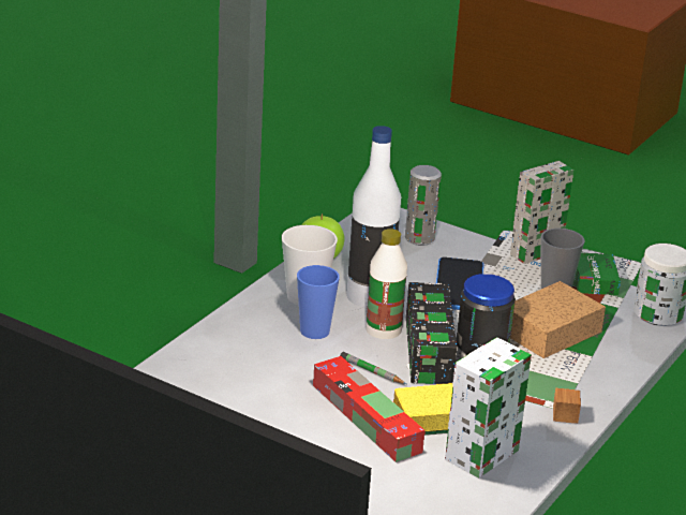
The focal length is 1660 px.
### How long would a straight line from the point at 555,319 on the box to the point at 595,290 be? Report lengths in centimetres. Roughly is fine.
~19 centimetres.

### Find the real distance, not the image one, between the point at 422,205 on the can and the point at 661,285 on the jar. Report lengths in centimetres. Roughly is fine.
~44 centimetres.

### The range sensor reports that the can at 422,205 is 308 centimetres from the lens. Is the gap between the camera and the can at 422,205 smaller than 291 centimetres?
No.

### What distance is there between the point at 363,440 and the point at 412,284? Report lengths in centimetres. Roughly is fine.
~37 centimetres.

